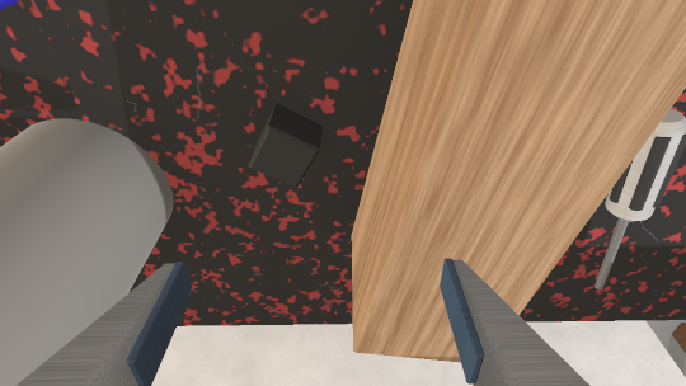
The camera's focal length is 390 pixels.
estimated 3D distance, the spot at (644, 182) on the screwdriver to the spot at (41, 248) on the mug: 23.2 cm
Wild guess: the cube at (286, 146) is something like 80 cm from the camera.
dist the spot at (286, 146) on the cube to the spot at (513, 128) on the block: 8.8 cm
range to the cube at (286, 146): 15.7 cm
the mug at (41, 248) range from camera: 12.8 cm
